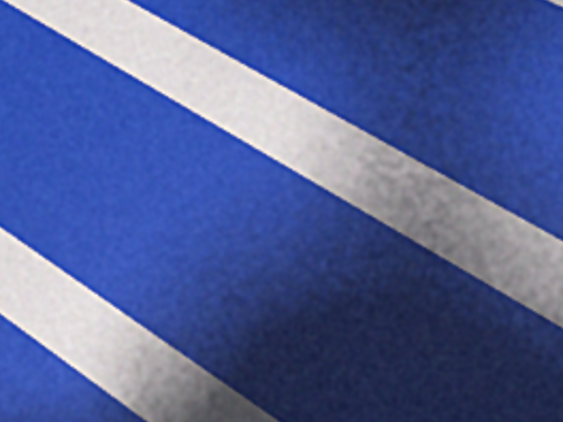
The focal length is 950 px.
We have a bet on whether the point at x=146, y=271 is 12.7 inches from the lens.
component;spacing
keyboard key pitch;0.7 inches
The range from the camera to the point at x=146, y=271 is 6 inches.
